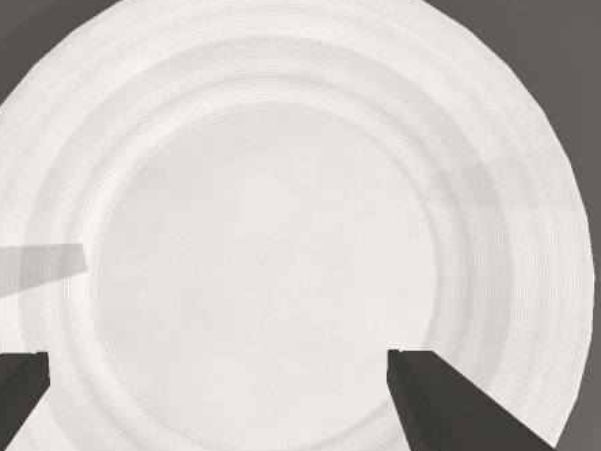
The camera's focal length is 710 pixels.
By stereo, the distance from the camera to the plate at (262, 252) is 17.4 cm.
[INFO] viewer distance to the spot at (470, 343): 16.2 cm.
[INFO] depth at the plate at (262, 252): 17.4 cm.
